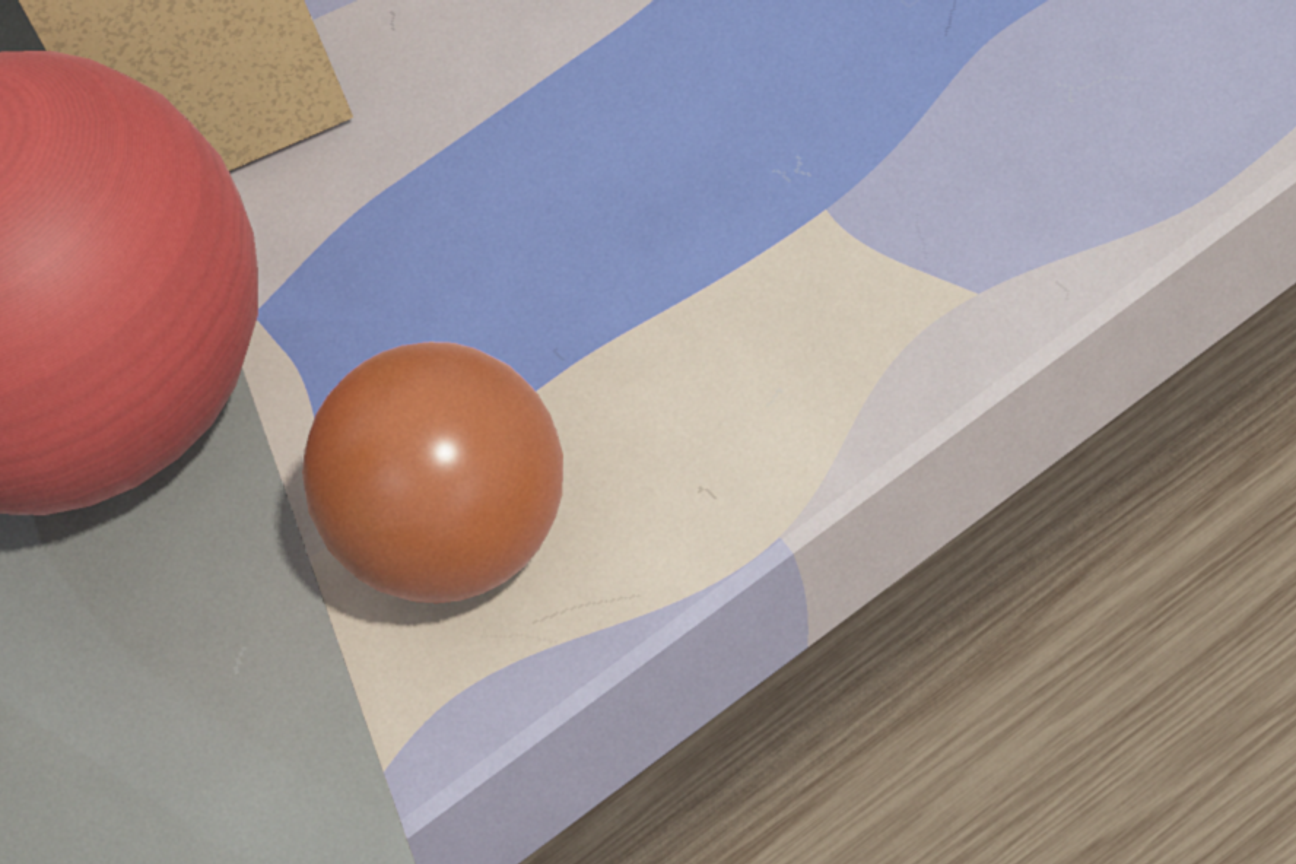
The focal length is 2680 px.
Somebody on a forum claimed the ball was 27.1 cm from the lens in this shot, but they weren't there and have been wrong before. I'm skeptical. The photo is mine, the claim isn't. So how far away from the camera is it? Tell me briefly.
Roughly 38.9 cm.
